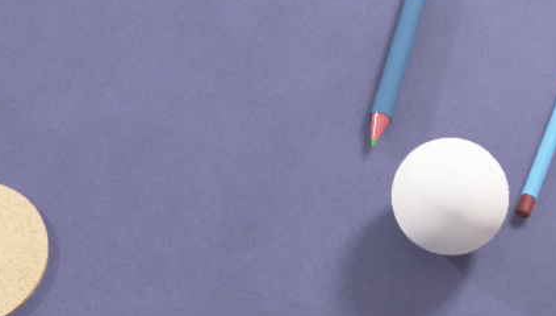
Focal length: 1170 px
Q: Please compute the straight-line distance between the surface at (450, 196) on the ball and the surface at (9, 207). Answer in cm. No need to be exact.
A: 26 centimeters.
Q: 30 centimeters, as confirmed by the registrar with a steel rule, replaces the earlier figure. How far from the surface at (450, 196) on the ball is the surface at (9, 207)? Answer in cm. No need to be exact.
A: 30 centimeters.
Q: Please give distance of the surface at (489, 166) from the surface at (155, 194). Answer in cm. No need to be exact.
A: 23 centimeters.
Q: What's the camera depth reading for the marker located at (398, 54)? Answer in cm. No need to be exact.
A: 86 centimeters.
